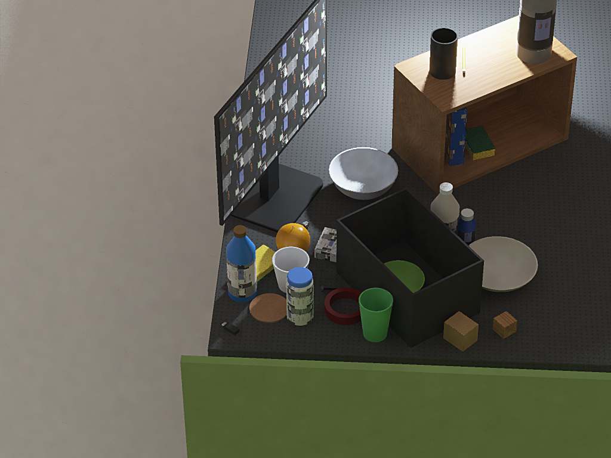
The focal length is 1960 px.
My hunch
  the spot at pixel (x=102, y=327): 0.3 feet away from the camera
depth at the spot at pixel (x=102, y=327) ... 18 feet
